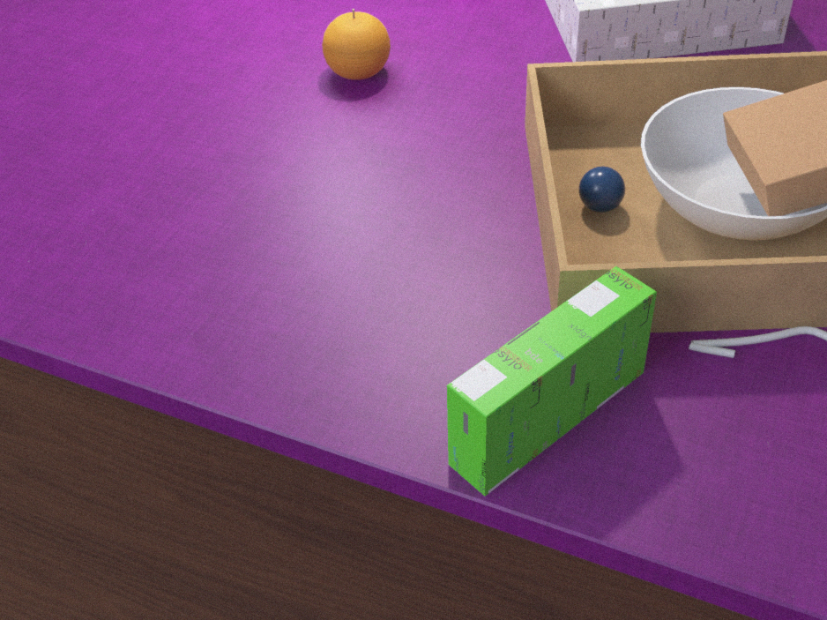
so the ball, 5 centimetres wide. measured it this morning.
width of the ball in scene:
5 centimetres
